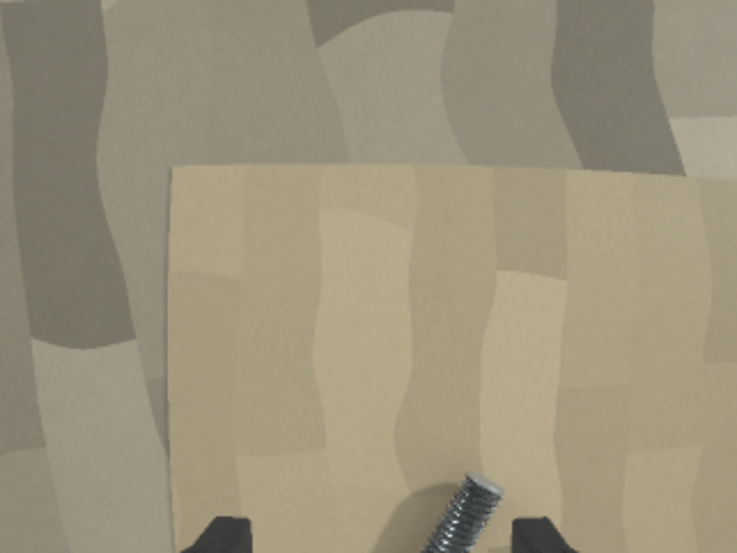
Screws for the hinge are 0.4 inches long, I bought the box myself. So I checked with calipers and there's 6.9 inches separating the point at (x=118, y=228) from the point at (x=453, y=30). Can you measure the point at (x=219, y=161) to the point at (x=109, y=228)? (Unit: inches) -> 2.3 inches
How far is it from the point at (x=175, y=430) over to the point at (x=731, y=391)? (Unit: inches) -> 10 inches
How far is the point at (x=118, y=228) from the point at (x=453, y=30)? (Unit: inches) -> 6.9 inches
